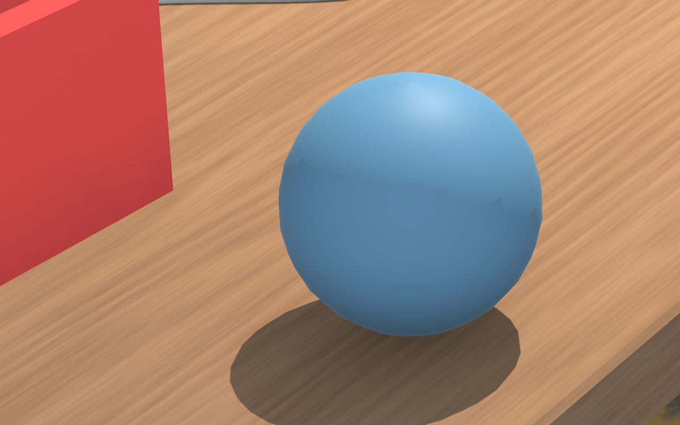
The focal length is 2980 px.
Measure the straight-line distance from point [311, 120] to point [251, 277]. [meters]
0.073 m
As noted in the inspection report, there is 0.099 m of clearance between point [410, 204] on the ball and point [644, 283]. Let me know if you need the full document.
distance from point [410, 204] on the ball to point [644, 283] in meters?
0.099 m
